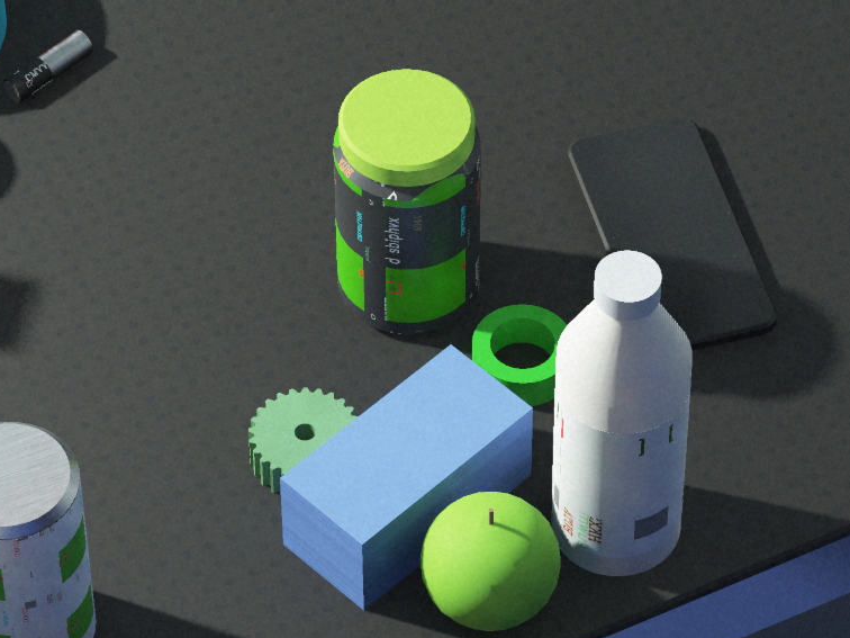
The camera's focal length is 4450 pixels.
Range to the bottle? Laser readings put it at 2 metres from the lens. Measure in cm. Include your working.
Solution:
Depth = 200.0 cm (from the question)
No estimate is needed, so the answer is 200.0 cm.
